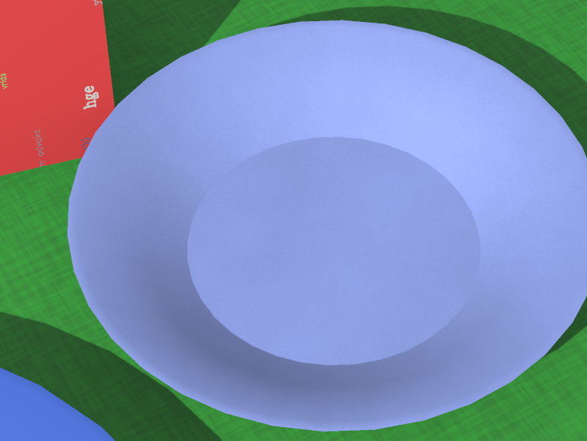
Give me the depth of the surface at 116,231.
Around 58 centimeters.
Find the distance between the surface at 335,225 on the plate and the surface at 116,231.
Around 6.8 centimeters.
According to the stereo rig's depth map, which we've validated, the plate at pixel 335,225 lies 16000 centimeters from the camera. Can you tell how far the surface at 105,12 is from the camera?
Around 66.3 centimeters.
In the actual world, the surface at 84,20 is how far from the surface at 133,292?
Around 8.3 centimeters.
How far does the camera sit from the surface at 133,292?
Around 56.6 centimeters.
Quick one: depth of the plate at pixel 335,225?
16000 centimeters can't be right. It looks like about 59.6 centimeters.
